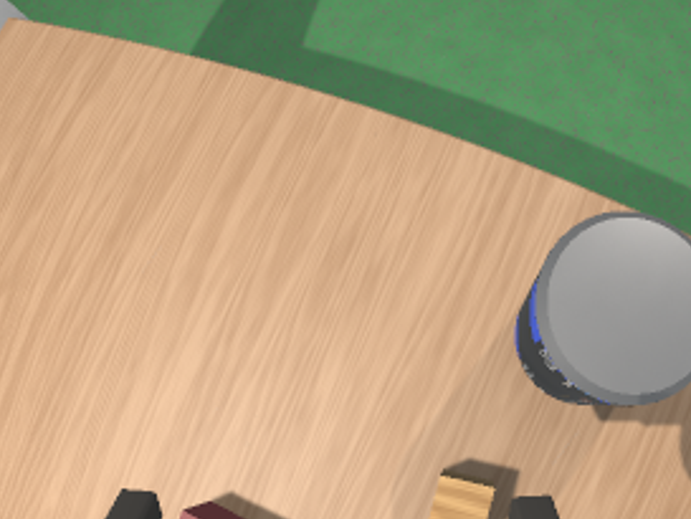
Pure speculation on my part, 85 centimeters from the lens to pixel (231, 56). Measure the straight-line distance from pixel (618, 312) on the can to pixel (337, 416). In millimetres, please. 173
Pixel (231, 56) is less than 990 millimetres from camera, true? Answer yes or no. No.
